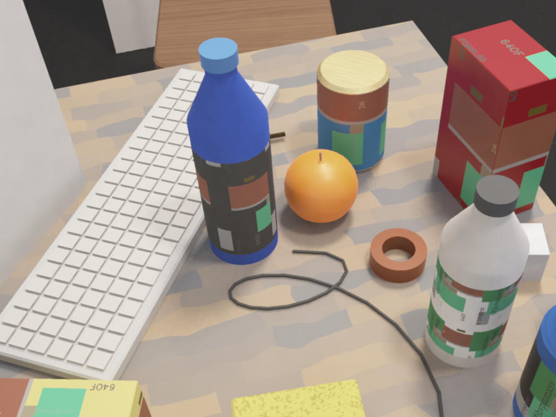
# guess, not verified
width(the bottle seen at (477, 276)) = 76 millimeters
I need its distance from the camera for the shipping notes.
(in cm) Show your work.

Actual size ~ 6.4 cm
Endpoints: (437, 258), (518, 283)
Size in the image = sqrt((518 - 437)**2 + (283 - 258)**2) = 85 px
Focal length ~ 710 px
Distance = focal length * actual size / size in the image = 710 * 6.4 / 85 = 53.5 cm
